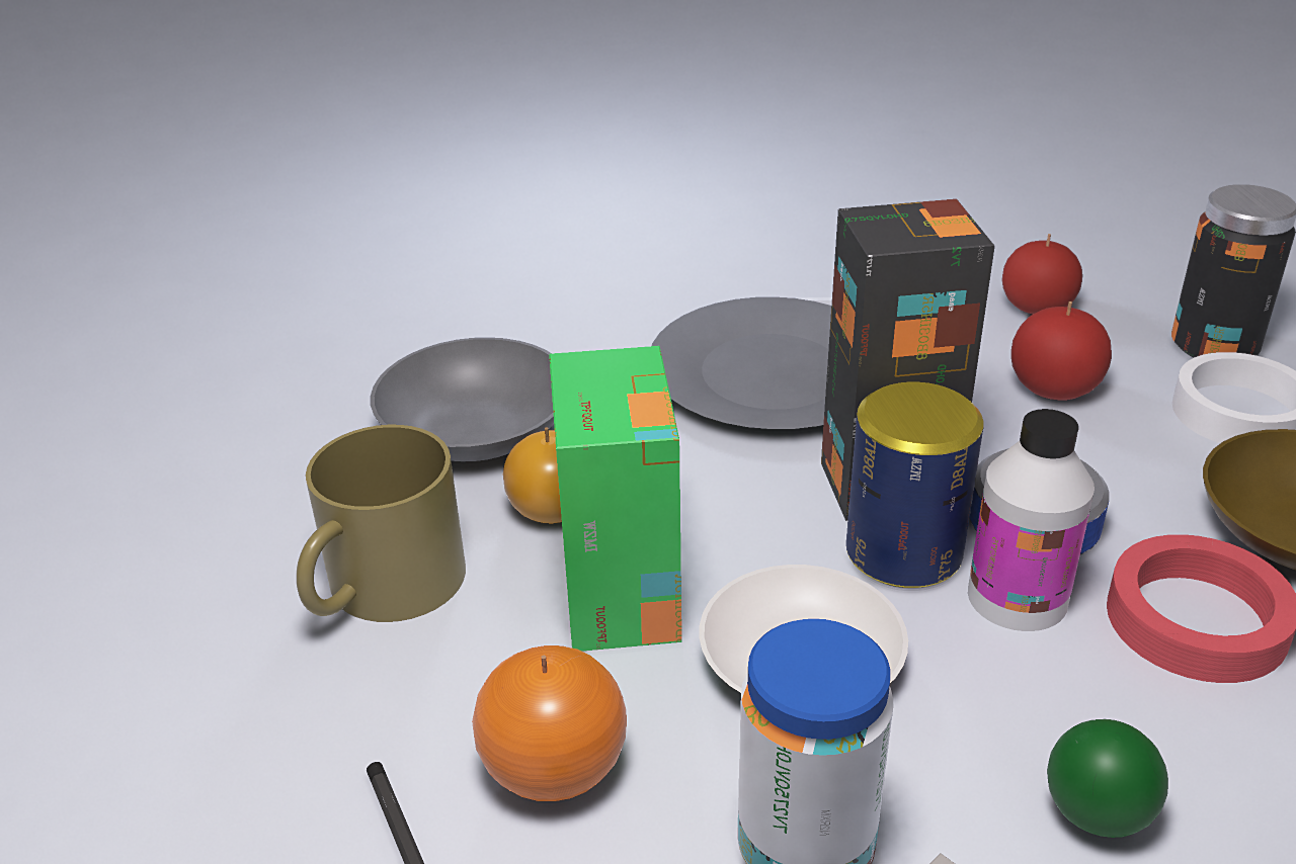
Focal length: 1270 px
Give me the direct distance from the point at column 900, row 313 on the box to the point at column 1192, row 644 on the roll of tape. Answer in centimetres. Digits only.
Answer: 24.9
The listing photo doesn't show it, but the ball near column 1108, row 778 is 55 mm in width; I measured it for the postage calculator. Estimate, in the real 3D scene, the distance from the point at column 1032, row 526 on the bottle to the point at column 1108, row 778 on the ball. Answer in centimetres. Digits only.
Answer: 15.6
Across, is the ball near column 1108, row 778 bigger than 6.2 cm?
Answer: Nope.
